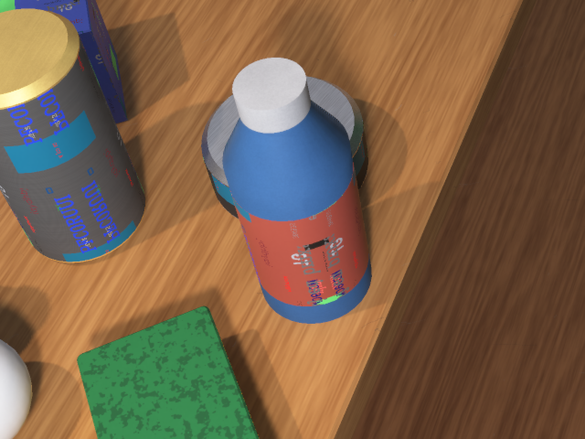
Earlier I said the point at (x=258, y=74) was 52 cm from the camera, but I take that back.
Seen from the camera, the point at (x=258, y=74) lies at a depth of 43 cm.
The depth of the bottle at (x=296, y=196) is 43 cm.
